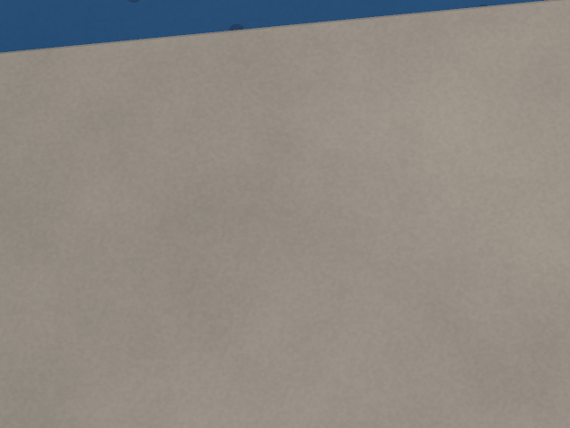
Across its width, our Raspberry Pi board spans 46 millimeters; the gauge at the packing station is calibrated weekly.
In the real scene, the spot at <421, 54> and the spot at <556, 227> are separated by 39 millimeters, point to point.
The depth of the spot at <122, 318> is 509 millimeters.
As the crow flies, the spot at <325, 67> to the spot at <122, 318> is 56 millimeters.
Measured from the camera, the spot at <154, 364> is 505 millimeters away.
